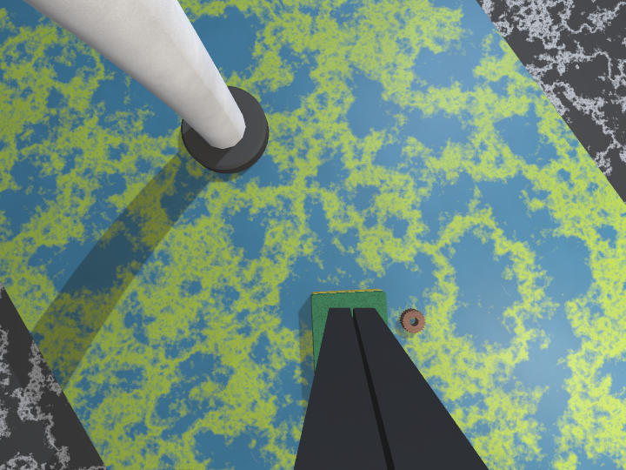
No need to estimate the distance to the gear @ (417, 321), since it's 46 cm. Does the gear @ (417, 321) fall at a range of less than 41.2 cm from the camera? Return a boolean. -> False
